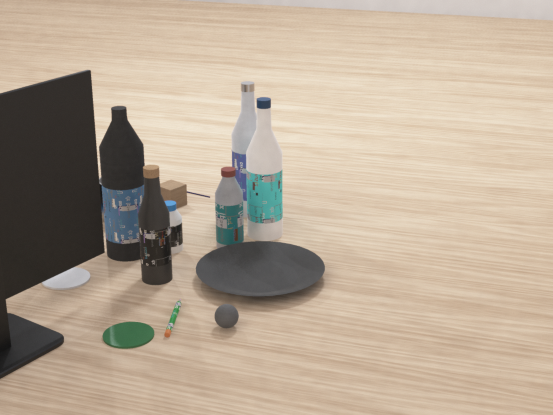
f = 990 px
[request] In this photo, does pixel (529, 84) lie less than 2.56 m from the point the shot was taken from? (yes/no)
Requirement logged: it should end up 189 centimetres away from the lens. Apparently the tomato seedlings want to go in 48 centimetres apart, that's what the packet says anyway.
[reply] No.
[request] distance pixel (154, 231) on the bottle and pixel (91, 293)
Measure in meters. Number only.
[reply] 0.17
